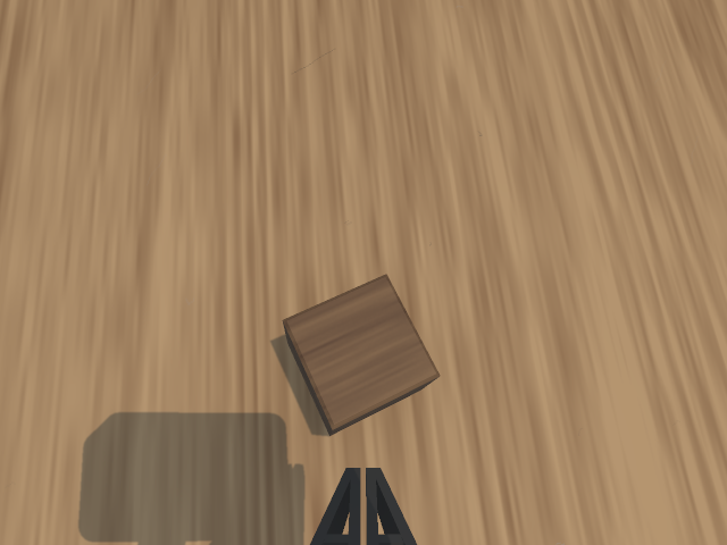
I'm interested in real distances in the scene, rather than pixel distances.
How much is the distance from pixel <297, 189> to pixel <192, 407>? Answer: about 0.099 m
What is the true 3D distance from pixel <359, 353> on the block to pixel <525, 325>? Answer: about 0.084 m
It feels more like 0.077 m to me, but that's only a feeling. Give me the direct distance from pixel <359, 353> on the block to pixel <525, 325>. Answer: about 0.084 m
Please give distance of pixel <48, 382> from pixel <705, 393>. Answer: about 0.256 m
